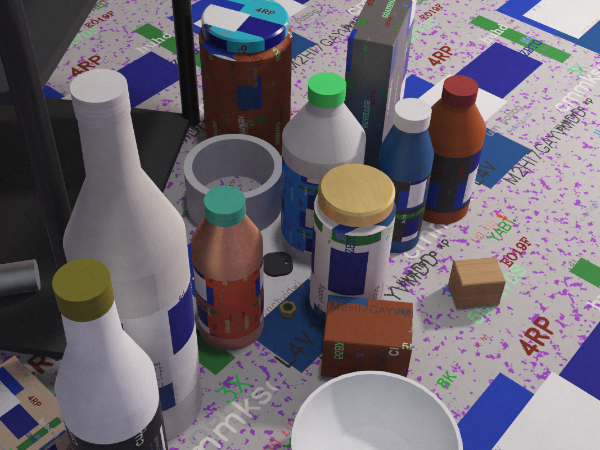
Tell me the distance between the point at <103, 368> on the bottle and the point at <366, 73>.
37 cm
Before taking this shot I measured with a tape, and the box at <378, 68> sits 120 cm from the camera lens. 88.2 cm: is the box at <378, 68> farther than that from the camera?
yes
